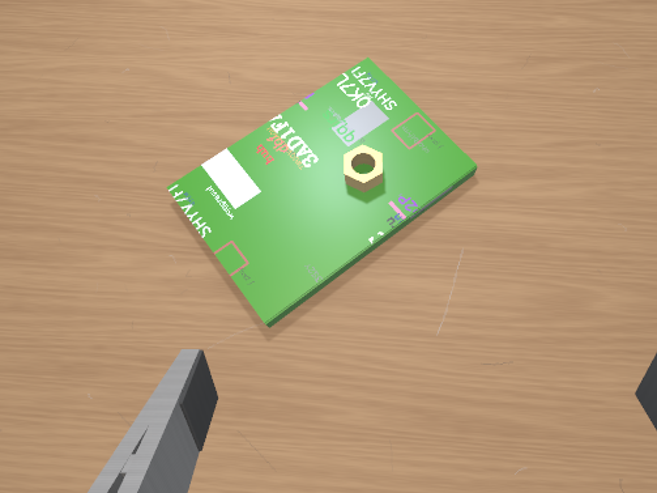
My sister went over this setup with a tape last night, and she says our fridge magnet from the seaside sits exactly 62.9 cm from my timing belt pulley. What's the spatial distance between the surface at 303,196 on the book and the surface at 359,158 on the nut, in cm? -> 4.7
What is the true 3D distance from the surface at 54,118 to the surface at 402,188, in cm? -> 27.8
